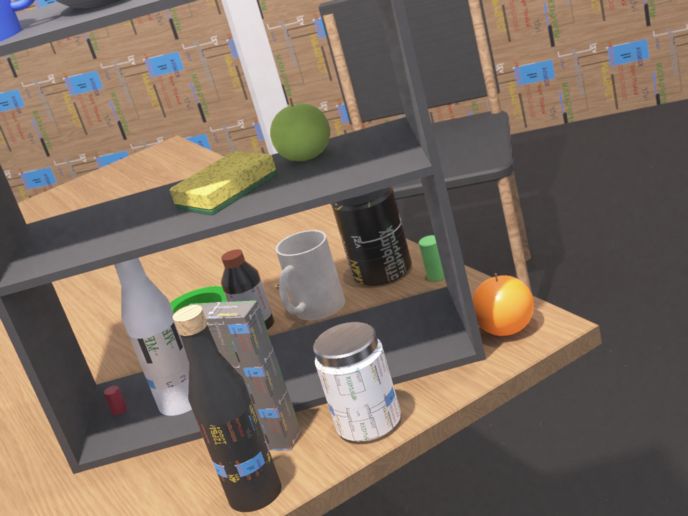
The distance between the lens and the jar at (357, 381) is 110 cm.
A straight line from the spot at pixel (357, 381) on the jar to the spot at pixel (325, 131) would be 30 cm long.
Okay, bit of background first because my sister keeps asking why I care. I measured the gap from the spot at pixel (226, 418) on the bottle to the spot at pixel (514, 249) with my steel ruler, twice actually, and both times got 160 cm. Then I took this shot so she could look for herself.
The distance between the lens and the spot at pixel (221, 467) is 106 cm.
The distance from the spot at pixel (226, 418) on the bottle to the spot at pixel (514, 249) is 160 cm.
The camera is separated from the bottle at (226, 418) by 103 cm.
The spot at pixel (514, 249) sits 252 cm from the camera.
